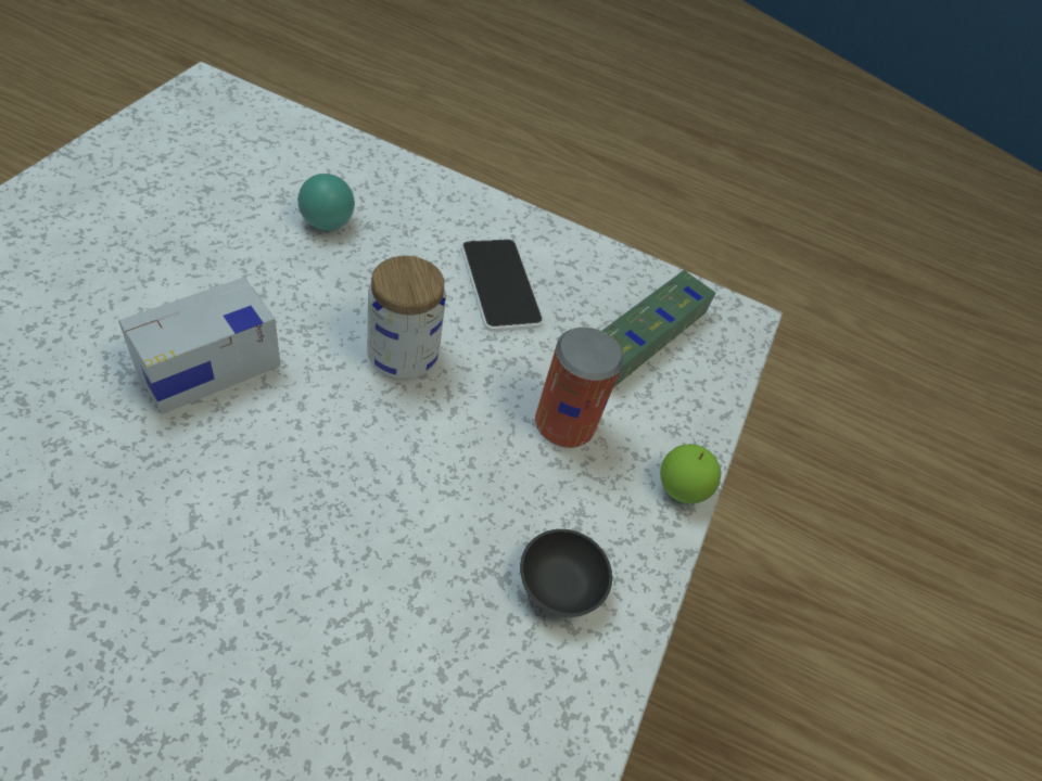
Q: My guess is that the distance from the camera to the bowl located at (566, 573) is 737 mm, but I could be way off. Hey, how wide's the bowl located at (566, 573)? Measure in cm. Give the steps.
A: Distance ≈ 71.4 cm
Opposite edges: (520, 572), (611, 572)
Size in pixels = 611 - 520 = 91 px
Focal length ≈ 790 px
Real size = distance × size in pixels / focal length = 71.4 × 91 / 790 = 8.2 cm
